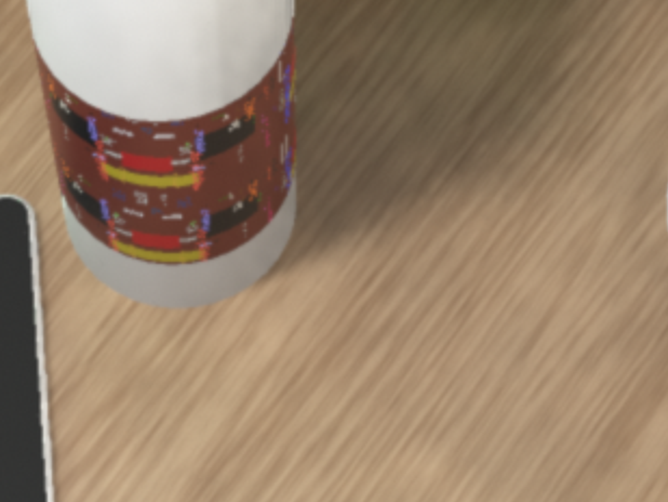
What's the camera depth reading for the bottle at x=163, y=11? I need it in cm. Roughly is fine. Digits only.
92

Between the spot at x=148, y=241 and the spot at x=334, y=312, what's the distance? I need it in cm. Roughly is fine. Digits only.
9

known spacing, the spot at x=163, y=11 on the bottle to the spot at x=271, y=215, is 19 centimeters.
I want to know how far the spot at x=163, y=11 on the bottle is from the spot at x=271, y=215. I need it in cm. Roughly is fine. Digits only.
19

